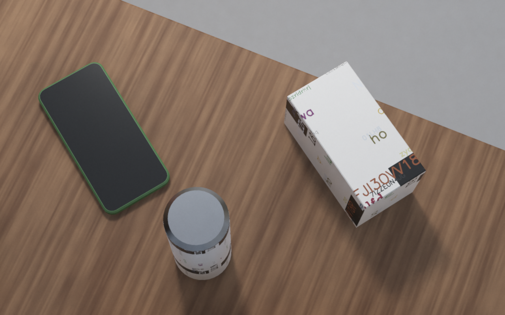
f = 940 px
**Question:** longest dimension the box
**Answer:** 137 mm

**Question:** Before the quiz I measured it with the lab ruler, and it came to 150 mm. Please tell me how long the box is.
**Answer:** 150 mm

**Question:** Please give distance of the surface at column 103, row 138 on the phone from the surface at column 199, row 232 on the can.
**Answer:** 221 mm

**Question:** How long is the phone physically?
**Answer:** 160 mm

